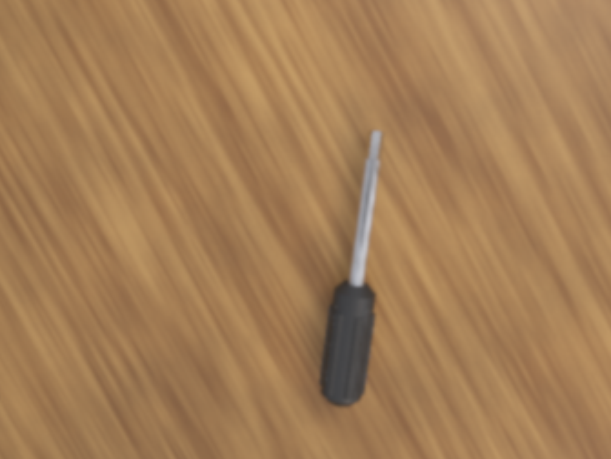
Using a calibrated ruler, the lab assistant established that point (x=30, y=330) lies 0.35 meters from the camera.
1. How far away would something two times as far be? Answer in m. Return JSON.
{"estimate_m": 0.7}
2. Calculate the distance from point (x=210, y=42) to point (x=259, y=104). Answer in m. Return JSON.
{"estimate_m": 0.04}
